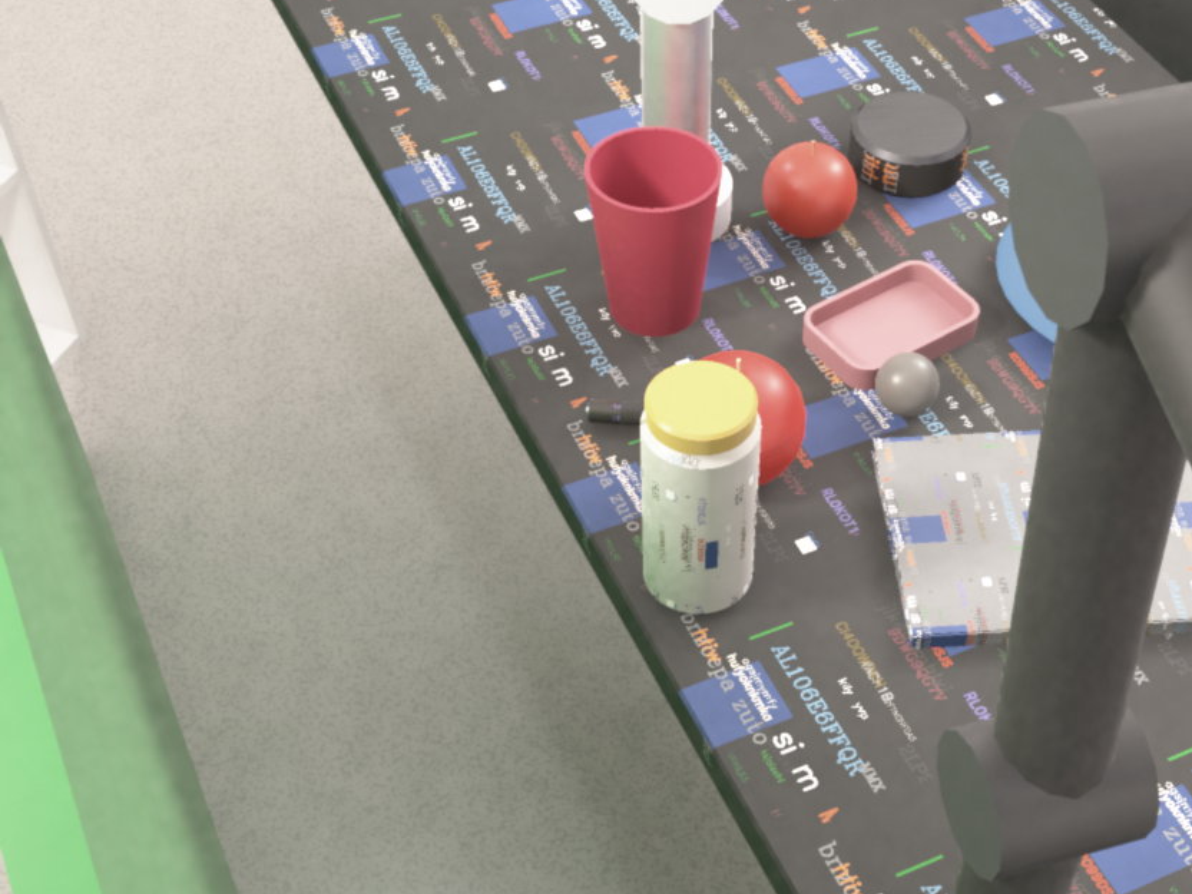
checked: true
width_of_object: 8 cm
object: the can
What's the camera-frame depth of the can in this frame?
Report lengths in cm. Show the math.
True size = 8.0 cm (from the question)
Opposite edges: (850, 144), (969, 144)
Size in pixels = 969 − 850 = 119 px
Focal length ≈ 1680 px
Distance = focal length × true size ÷ size in pixels = 1680 × 8.0 ÷ 119 = 112.9 cm
